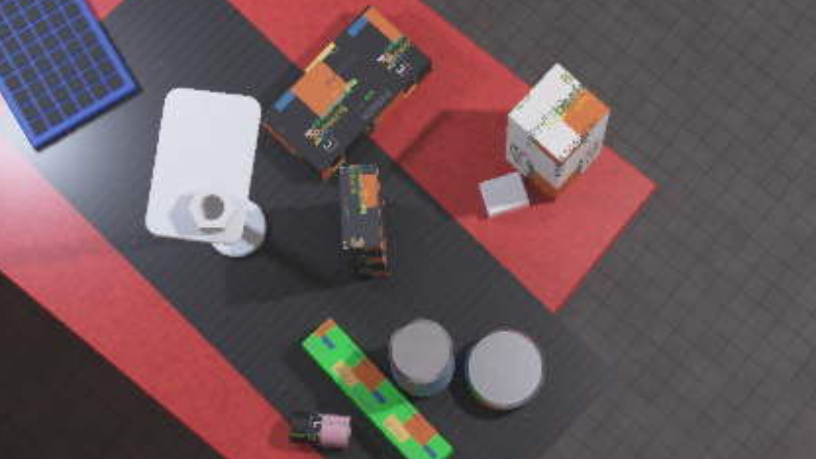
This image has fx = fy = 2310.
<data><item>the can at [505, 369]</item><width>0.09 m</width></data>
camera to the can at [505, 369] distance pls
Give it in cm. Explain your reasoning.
Real size = 9.0 cm, as given
Edges: (465, 369), (544, 369)
Size in pixels = 544 - 465 = 79 px
Distance = focal length * real size / size in pixels = 2310 * 9.0 / 79 = 263.2 cm
